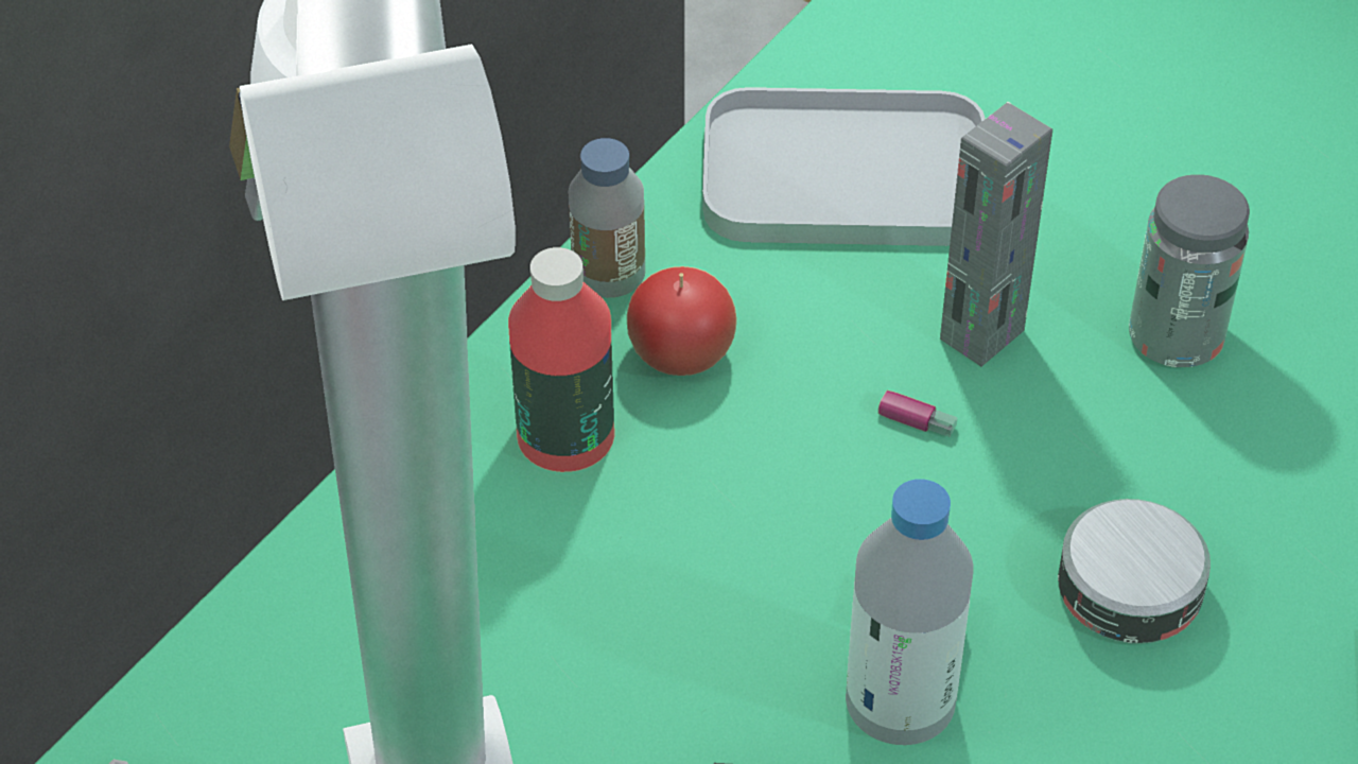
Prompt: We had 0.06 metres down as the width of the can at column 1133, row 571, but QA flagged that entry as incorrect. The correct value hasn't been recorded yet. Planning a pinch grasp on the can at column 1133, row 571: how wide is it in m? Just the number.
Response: 0.08

